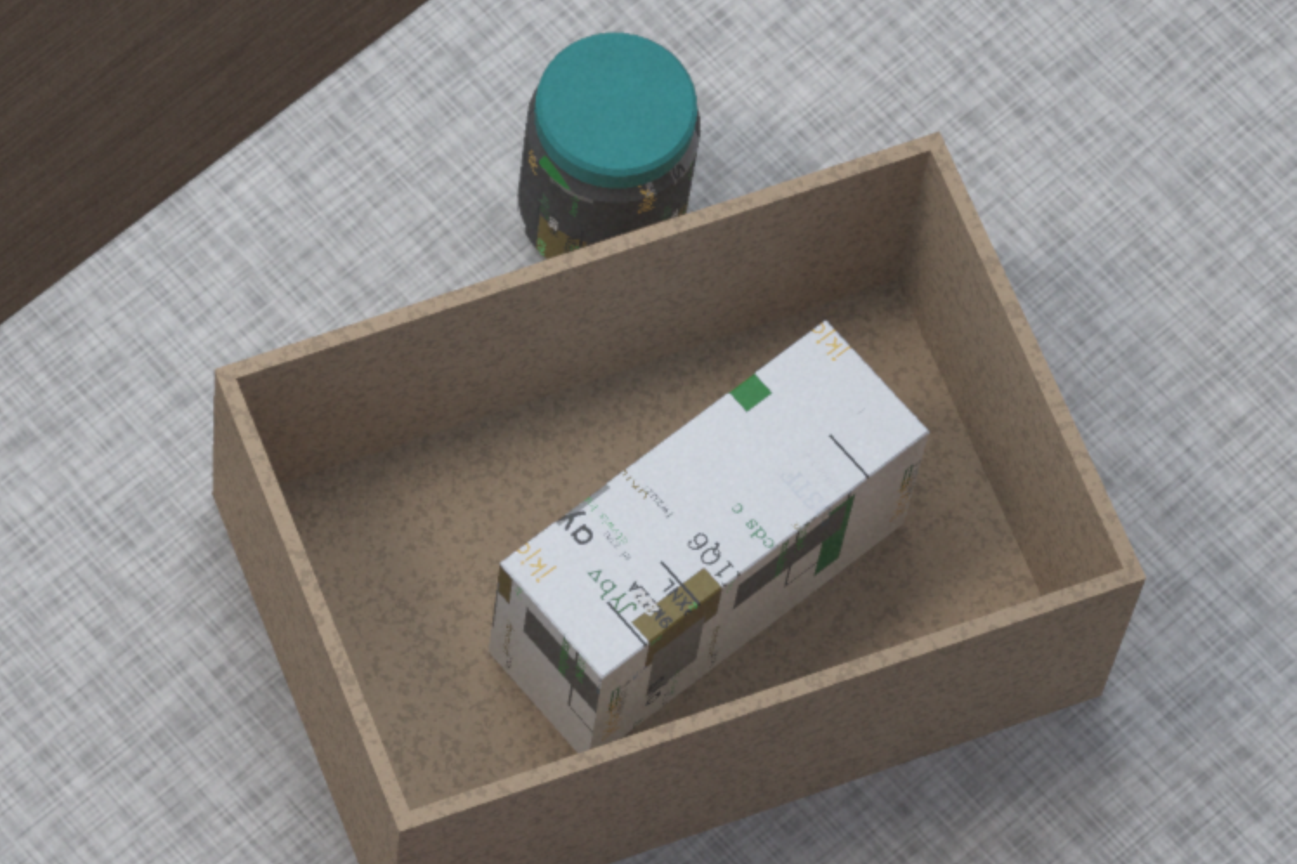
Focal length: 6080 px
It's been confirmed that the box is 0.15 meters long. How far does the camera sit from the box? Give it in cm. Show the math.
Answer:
Real span = 15.0 cm (your figure)
Opposite edges: (517, 683), (896, 396)
Span in the image = √((896 − 517)² + (683 − 396)²) = 475 px
Depth = focal length × real span ÷ span in the image = 6080 × 15.0 ÷ 475 = 192.0 cm
